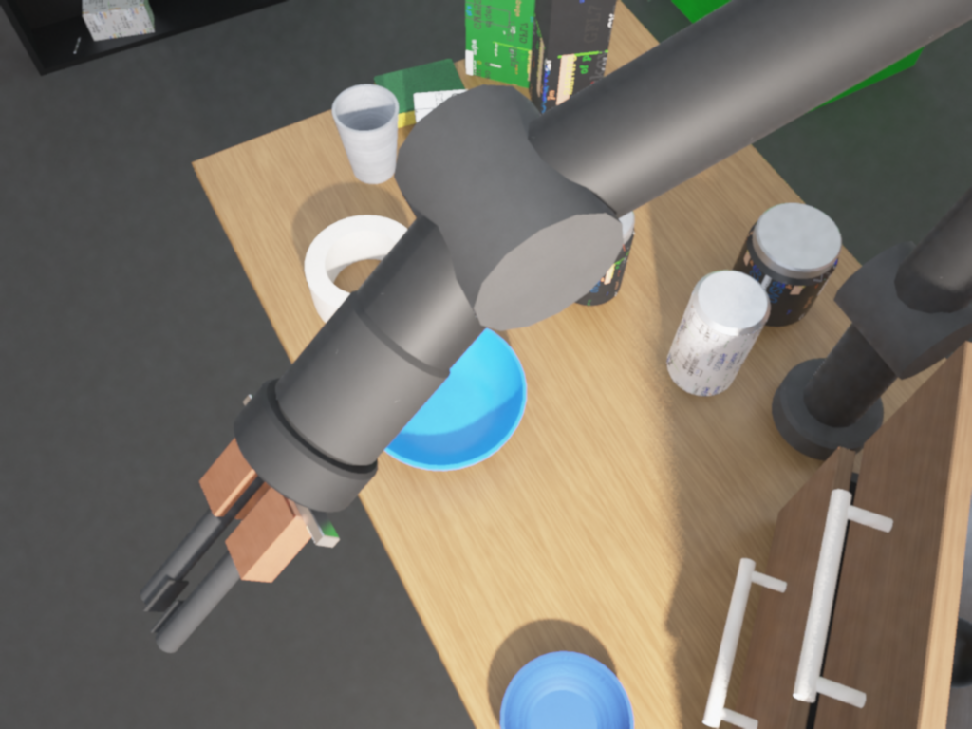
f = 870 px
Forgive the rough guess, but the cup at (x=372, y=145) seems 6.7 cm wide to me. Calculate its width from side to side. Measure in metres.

0.058 m

